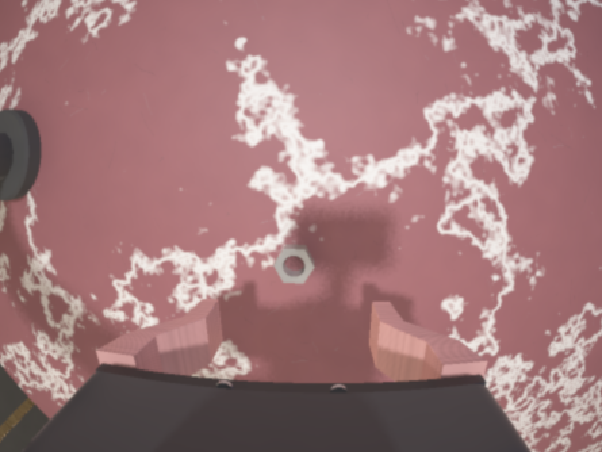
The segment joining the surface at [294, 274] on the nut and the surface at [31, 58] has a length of 331mm.
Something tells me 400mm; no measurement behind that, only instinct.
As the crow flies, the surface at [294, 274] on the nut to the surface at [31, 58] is 331mm.
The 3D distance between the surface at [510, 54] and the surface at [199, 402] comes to 300mm.
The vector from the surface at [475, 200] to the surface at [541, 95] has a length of 113mm.
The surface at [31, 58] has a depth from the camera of 226mm.
